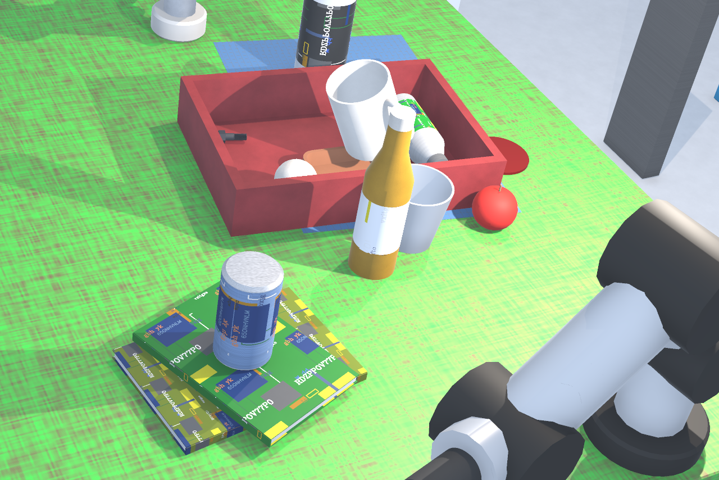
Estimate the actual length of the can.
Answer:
0.13 m
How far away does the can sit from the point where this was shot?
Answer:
1.33 m
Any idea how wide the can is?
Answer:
0.06 m
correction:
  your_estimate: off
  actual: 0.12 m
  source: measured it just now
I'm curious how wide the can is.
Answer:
0.12 m
